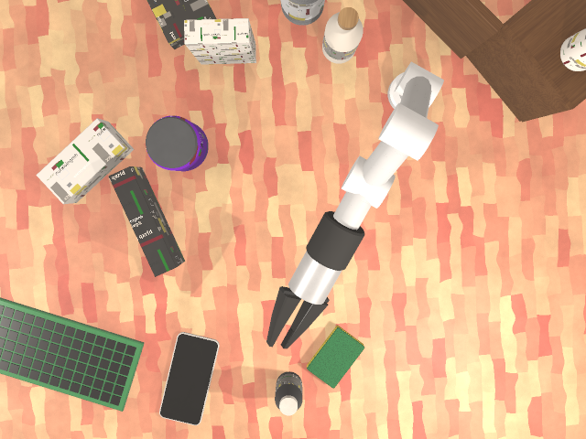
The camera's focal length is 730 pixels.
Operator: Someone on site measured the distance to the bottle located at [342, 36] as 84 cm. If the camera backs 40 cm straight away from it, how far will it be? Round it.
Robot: 124 cm.
